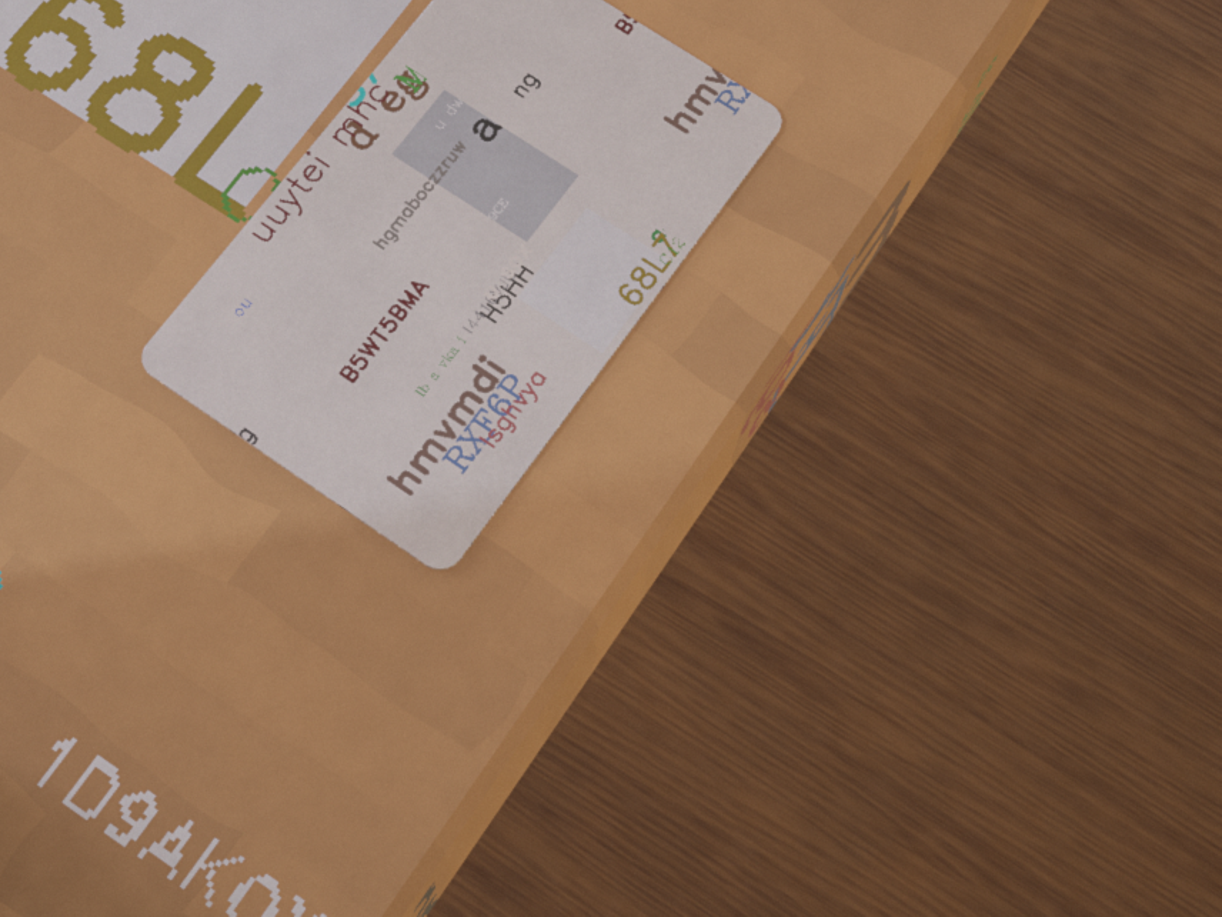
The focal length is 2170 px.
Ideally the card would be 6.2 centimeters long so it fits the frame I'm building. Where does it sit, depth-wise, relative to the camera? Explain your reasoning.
Physical size ≈ 8.6 cm
Opposite edges: (289, 470), (628, 16)
Size in pixels = √((628 − 289)² + (470 − 16)²) = 567 px
Depth = focal length × physical size ÷ size in pixels = 2170 × 8.6 ÷ 567 = 32.9 cm
